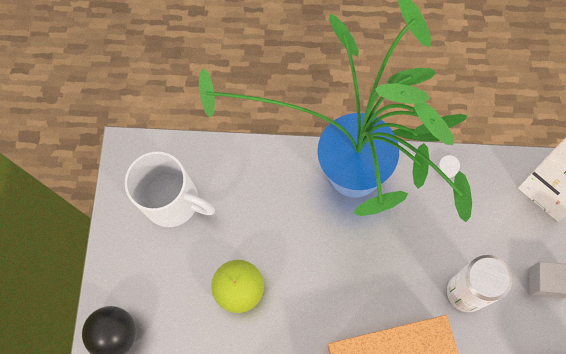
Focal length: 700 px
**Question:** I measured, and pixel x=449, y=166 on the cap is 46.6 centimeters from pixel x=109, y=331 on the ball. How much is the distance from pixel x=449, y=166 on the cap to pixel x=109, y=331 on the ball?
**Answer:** 46.6 centimeters

